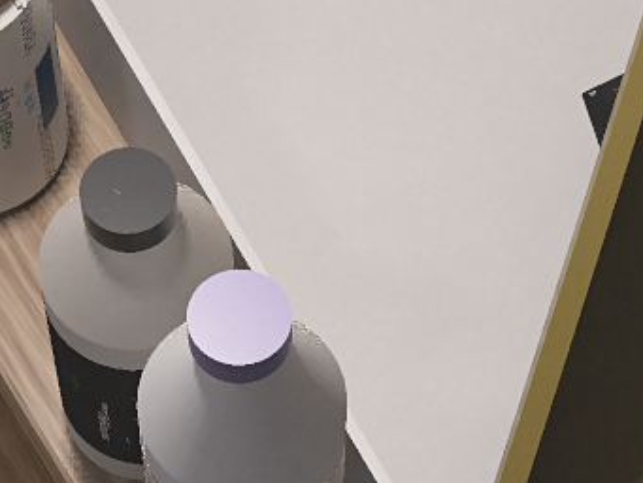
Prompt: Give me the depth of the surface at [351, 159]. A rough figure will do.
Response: approximately 1.01 meters

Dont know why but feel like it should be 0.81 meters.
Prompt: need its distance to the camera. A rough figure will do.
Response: approximately 1.01 meters

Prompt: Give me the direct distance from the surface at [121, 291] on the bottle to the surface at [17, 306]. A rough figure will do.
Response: approximately 0.15 meters

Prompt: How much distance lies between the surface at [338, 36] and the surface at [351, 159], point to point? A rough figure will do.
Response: approximately 0.05 meters

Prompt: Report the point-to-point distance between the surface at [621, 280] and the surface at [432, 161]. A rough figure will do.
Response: approximately 0.13 meters

